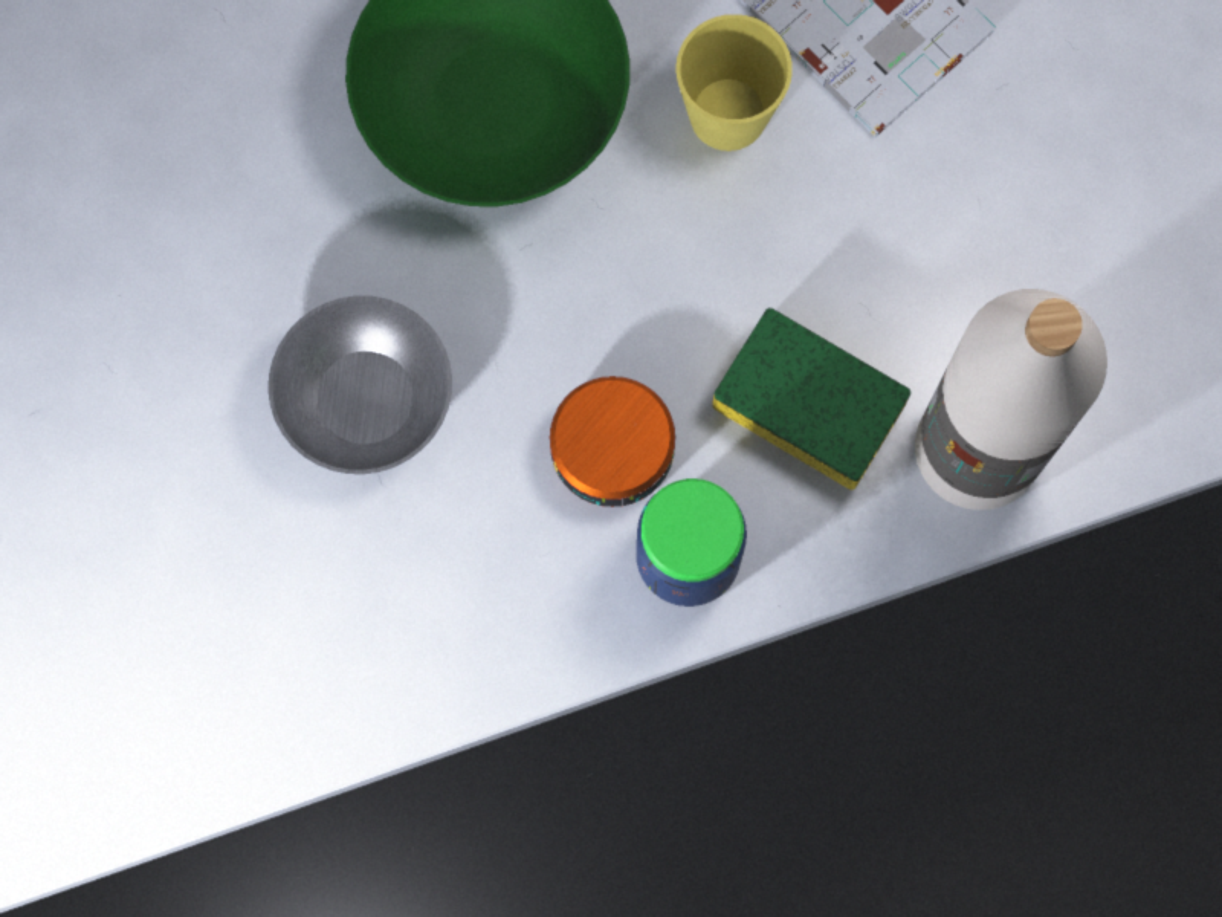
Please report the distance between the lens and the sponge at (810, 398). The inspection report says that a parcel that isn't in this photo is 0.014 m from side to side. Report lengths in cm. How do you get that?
True span ~ 11.4 cm
Endpoints: (738, 355), (883, 441)
Span in the image = sqrt((883 - 738)**2 + (441 - 355)**2) = 169 px
Focal length ~ 2530 px
Depth = focal length * true span / span in the image = 2530 * 11.4 / 169 = 170.7 cm
